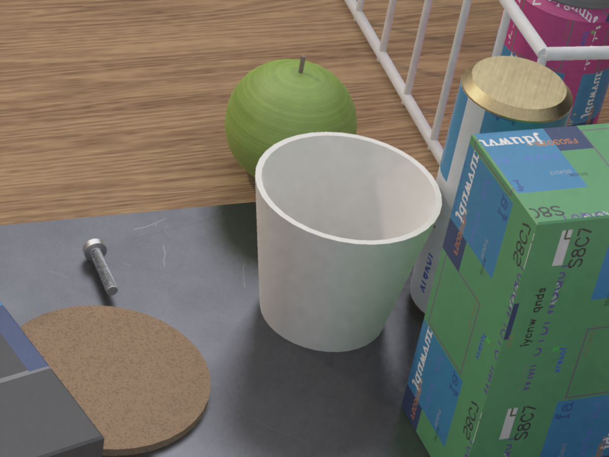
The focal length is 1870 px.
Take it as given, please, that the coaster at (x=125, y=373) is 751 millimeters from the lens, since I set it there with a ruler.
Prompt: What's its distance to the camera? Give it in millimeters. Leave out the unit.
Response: 751

